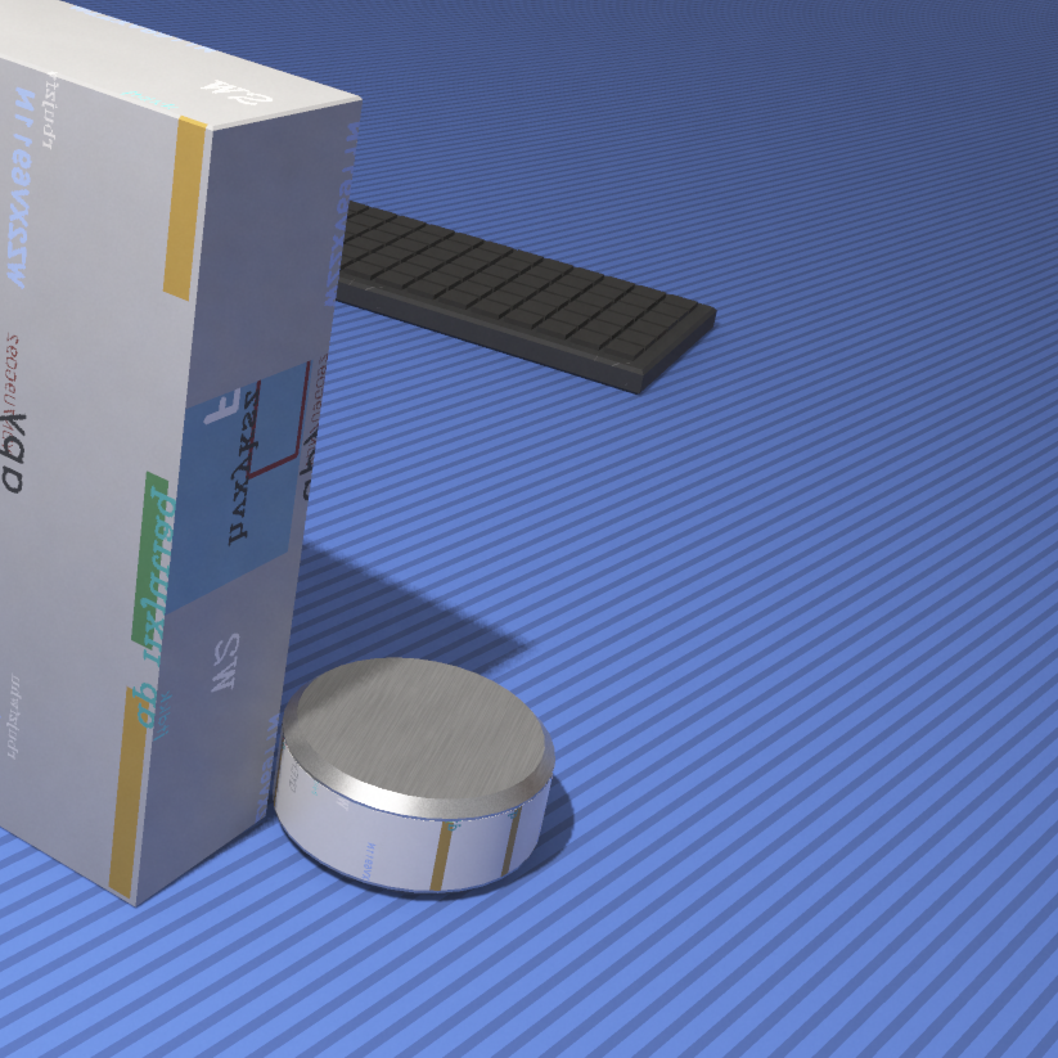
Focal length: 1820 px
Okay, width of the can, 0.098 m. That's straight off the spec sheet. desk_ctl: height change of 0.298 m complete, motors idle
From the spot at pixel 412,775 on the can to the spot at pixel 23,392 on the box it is 0.191 m.
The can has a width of 0.098 m.
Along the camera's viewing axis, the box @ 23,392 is 0.573 m out.
